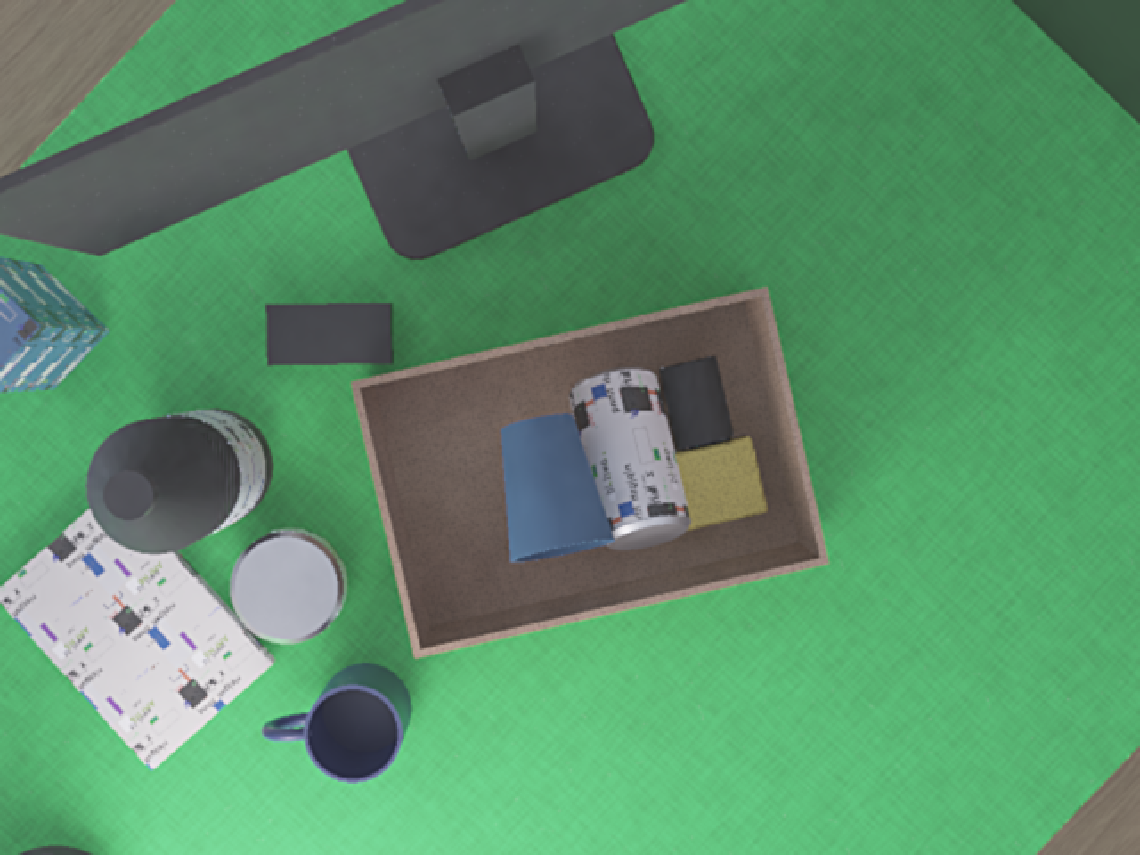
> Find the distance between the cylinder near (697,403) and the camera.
4.7 ft
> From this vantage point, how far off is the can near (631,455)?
4.5 ft
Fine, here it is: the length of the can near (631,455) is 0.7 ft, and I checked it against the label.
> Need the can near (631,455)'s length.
0.7 ft
